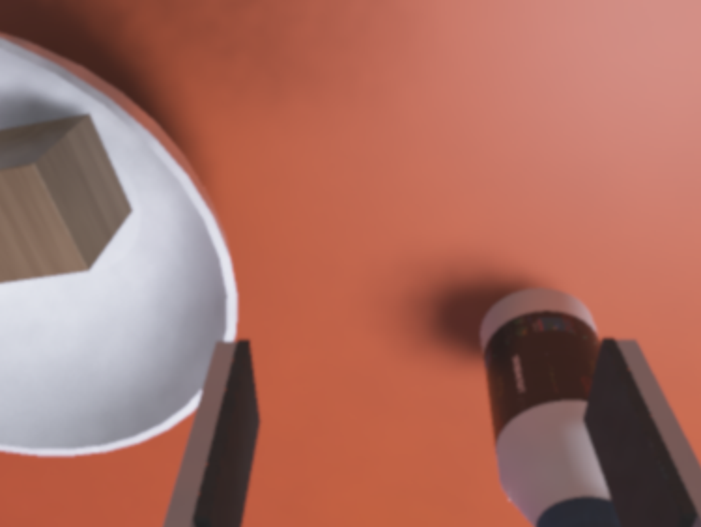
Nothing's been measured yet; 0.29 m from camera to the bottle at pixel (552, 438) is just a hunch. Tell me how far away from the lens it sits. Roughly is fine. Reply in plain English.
The range from the camera to the bottle at pixel (552, 438) is 0.22 m.

